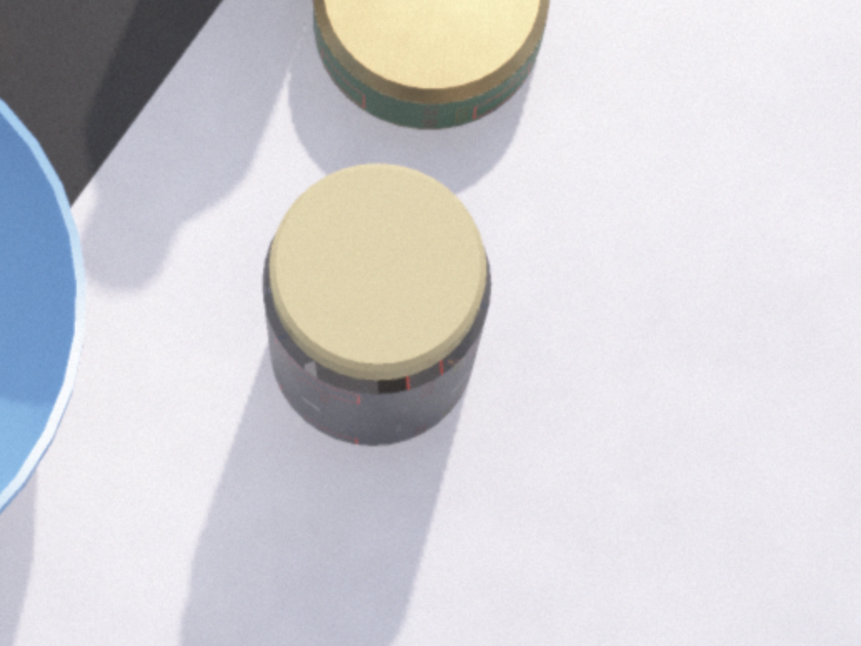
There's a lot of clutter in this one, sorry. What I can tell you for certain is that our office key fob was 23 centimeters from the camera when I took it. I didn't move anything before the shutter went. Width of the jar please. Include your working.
Distance from the camera ≈ 65.6 cm
Edges: (263, 304), (488, 304)
Apparent size = 488 - 263 = 225 px
Focal length ≈ 2080 px
Physical size = distance from the camera · apparent size / focal length = 65.6 · 225 / 2080 = 7.1 cm
